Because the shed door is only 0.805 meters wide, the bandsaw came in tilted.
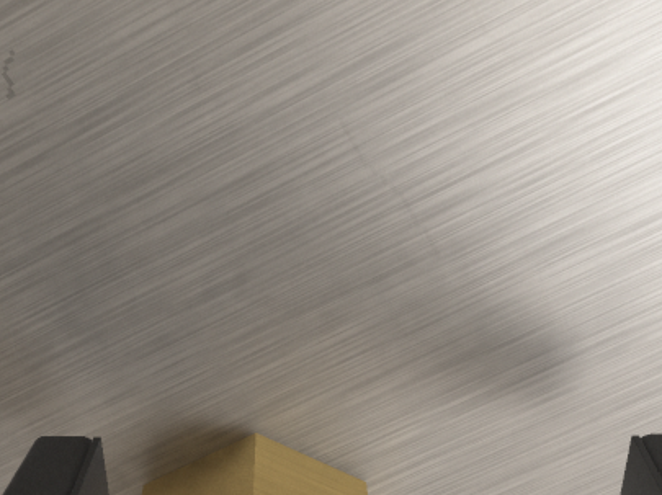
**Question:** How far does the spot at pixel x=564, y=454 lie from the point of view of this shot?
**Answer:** approximately 0.12 meters

